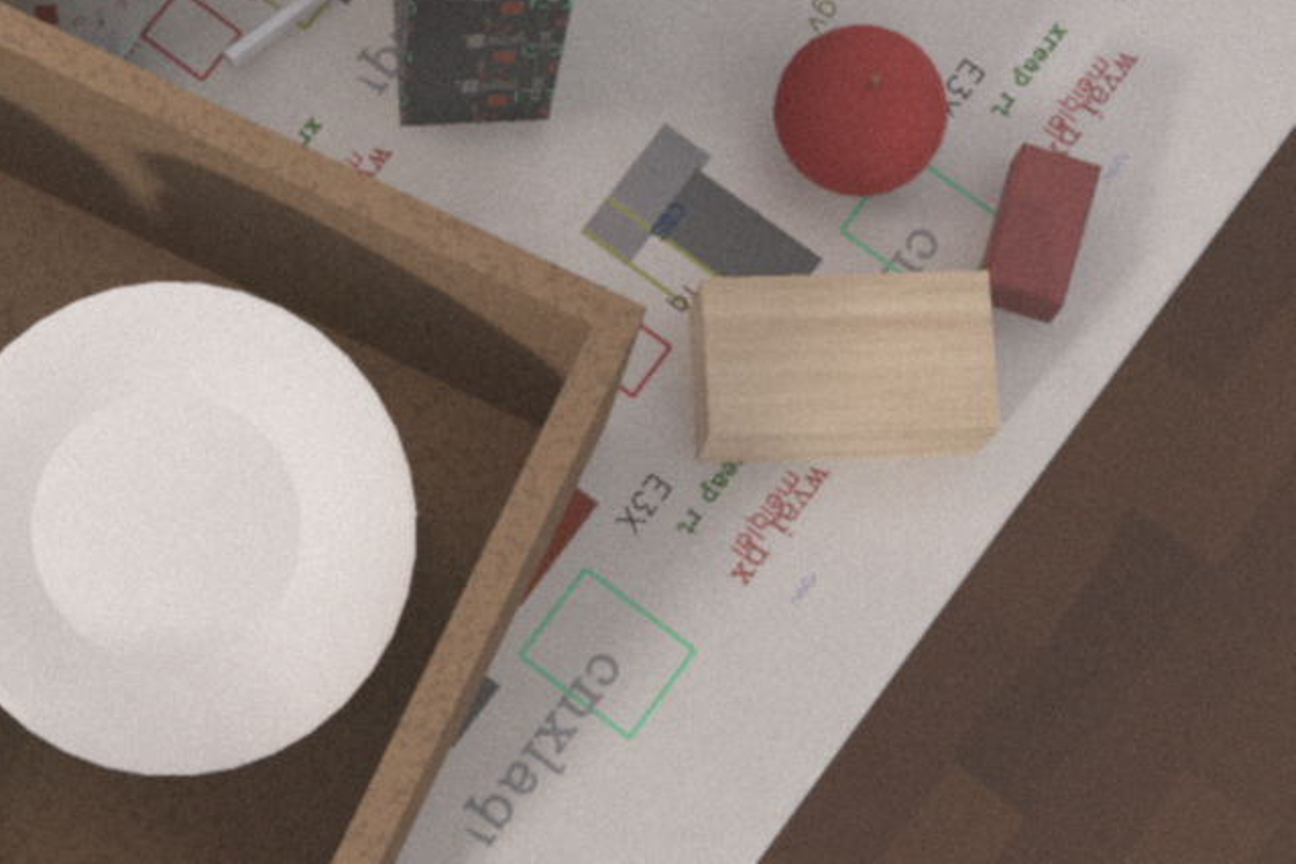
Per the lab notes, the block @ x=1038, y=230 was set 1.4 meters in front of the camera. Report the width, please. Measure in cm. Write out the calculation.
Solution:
Distance from the camera = 140.0 cm (your figure)
Edges: (993, 221), (1079, 245)
Size in pixels = √((1079 − 993)² + (245 − 221)²) = 89 px
Focal length ≈ 3900 px
Actual size = distance from the camera × size in pixels ÷ focal length = 140.0 × 89 ÷ 3900 = 3.2 cm
